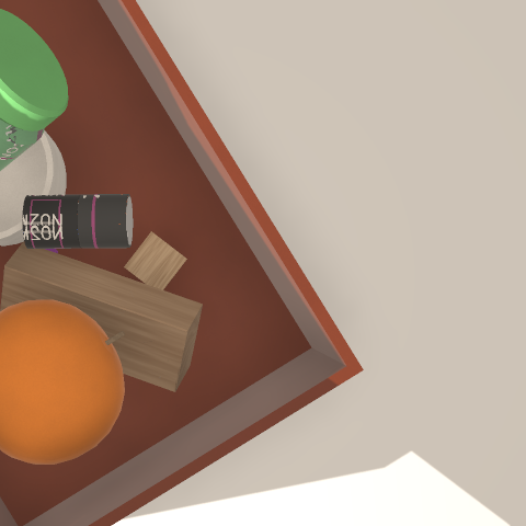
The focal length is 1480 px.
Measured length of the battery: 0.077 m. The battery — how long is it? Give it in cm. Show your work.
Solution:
Real span = 7.7 cm (as stated)
No estimate is needed, so the answer is 7.7 cm.
